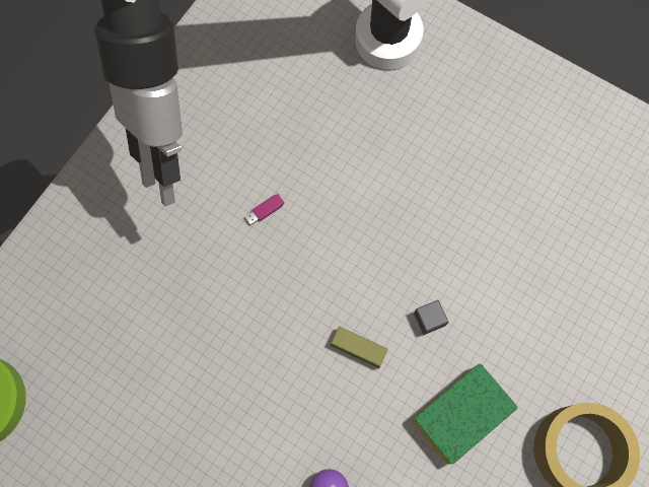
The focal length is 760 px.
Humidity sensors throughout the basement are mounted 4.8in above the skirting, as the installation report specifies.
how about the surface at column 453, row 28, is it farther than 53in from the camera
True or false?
False.
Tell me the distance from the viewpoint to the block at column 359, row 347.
About 33.8in.
